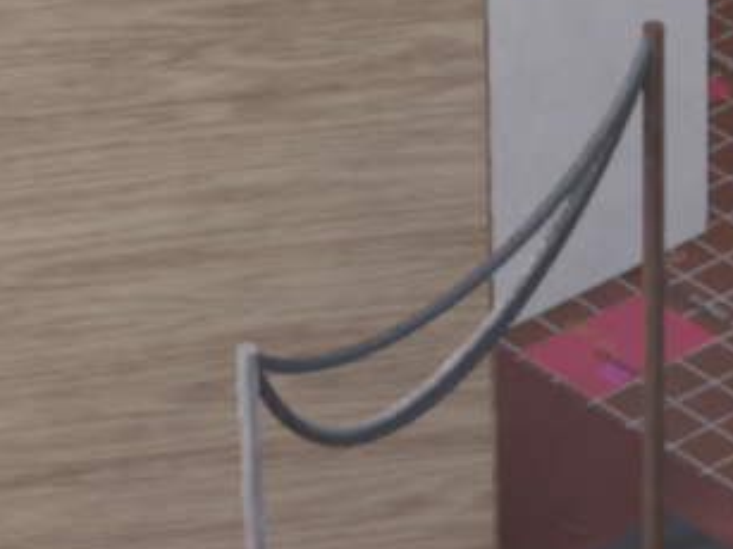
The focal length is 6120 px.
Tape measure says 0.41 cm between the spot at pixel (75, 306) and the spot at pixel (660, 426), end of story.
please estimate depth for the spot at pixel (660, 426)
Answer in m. The camera is 4.08 m from the spot at pixel (660, 426).
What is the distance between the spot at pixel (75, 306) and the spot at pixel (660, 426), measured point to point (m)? It looks closer to 0.41 m, so I'd double-check that 0.41 cm.
